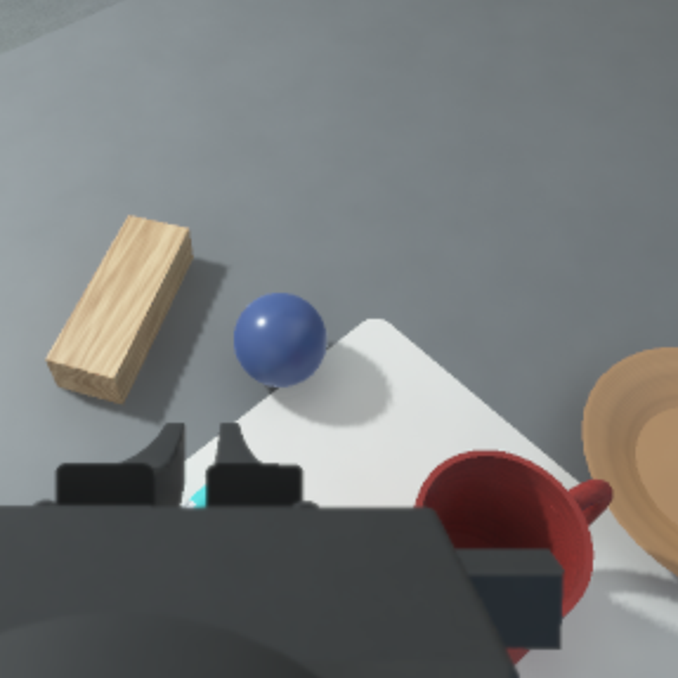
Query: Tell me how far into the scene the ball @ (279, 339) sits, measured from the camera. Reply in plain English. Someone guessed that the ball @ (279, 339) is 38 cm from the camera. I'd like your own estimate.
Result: Around 42.6 cm.
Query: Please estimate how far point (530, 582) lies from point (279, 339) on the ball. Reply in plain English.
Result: Roughly 32.7 cm in a straight line.
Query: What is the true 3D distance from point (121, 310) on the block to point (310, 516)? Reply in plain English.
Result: My estimate is 38.8 cm.
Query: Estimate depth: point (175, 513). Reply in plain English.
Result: Point (175, 513) sits about 9.2 cm away.
